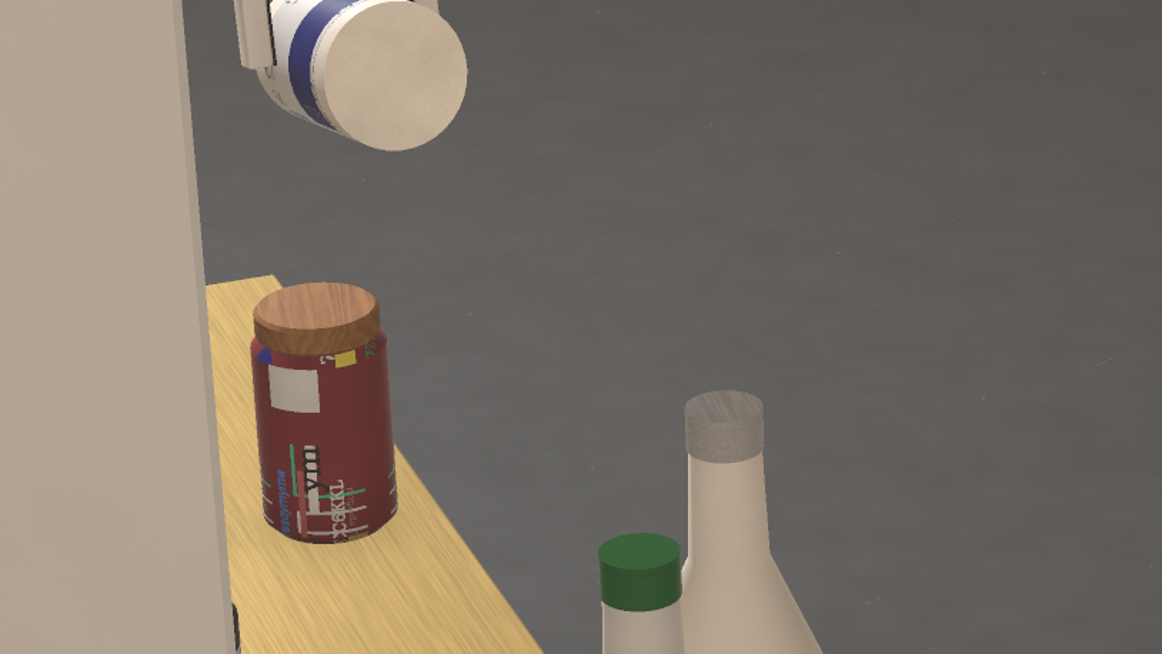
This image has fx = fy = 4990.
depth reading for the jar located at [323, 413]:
2.47 m
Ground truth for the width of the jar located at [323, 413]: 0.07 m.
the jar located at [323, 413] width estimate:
0.07 m
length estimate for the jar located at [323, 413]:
0.14 m
